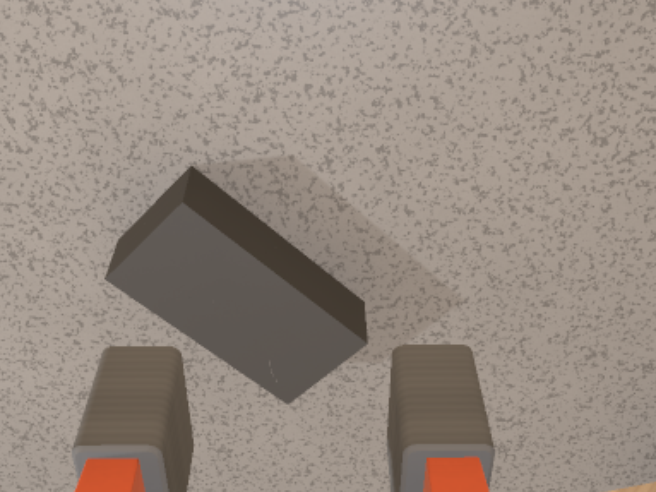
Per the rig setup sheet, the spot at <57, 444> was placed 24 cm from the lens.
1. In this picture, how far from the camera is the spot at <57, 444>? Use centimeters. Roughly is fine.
24 cm
